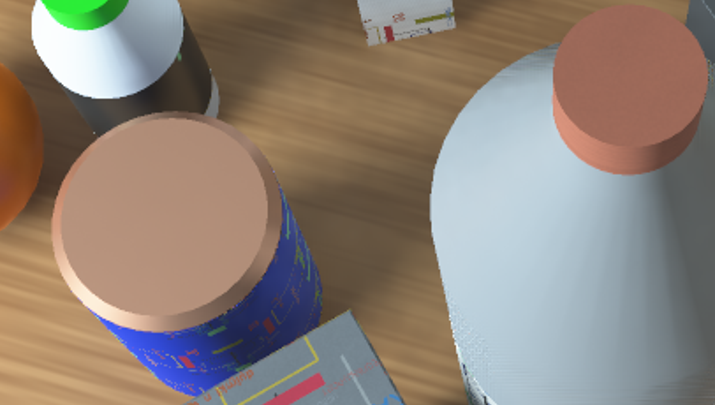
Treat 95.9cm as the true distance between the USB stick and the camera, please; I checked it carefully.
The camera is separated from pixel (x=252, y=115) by 66.5cm.
